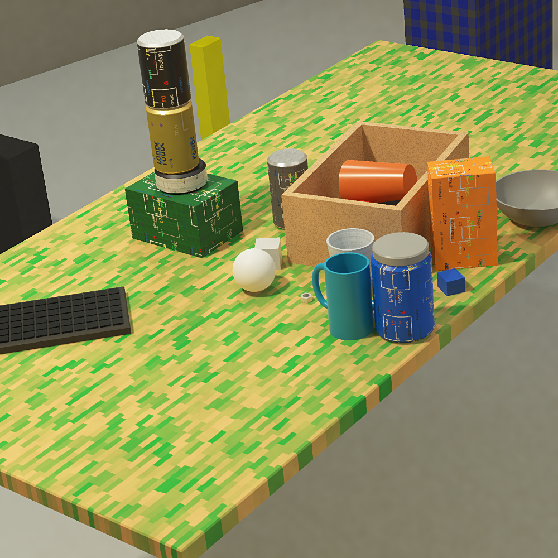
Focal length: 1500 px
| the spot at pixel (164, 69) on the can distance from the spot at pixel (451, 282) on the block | 55cm |
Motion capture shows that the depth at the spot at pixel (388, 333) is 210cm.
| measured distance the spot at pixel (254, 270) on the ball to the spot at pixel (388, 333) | 25cm |
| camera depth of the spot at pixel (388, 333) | 210cm |
